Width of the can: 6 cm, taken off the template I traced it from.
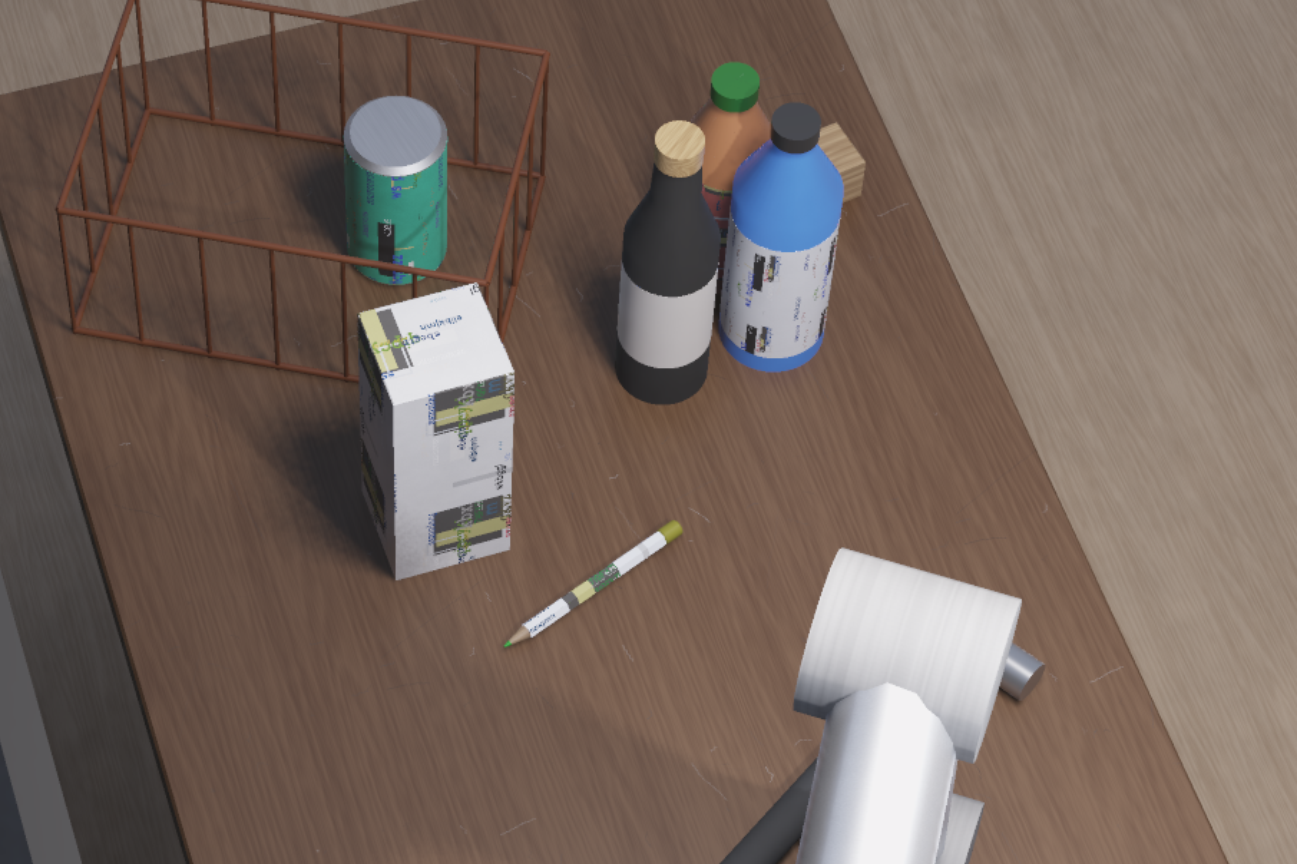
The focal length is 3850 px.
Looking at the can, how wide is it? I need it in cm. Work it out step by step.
Actual size ≈ 6.0 cm (as stated)
Answer: 6.0 cm
